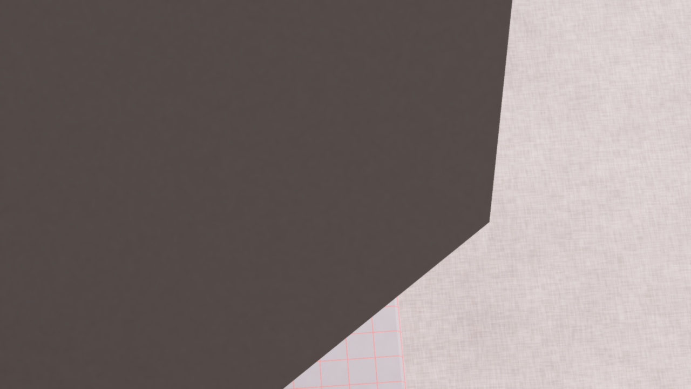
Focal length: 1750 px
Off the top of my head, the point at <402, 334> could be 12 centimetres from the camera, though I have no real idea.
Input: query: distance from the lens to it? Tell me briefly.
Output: 153.6 centimetres from the camera.
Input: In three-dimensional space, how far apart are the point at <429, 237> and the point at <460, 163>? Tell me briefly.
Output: 3.8 centimetres
